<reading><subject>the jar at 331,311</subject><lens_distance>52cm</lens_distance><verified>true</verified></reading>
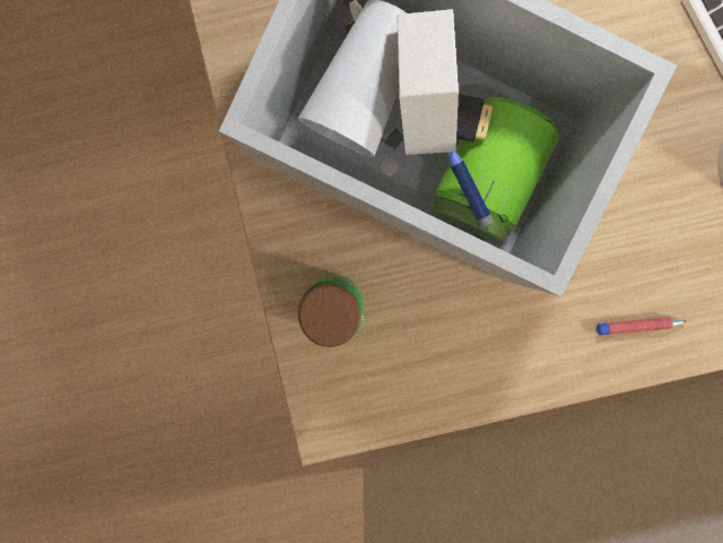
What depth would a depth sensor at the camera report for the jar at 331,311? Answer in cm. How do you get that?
Depth = 52.0 cm (your figure)
So the depth is 52.0 cm.
